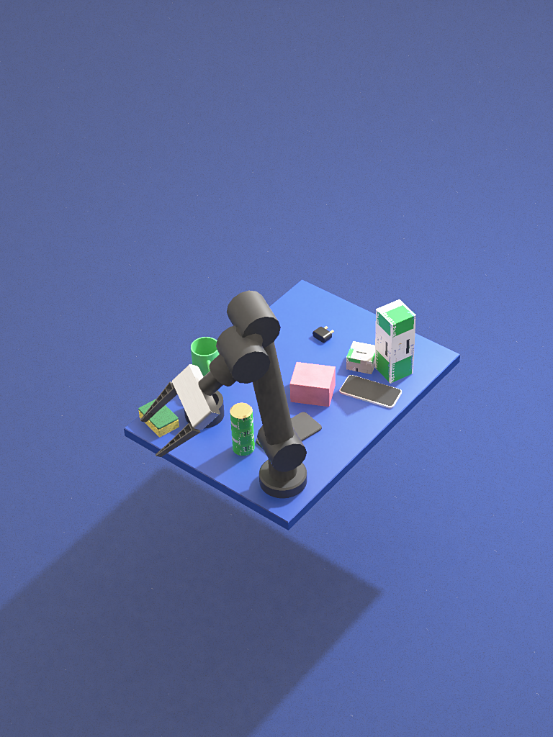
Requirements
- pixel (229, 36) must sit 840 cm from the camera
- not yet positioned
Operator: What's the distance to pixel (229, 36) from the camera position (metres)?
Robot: 6.28 metres
